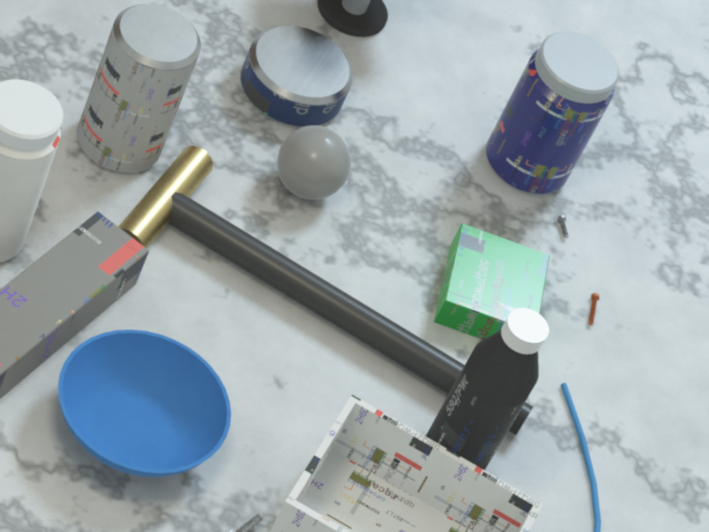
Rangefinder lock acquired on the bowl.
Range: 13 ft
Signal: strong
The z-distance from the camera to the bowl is 13 ft.
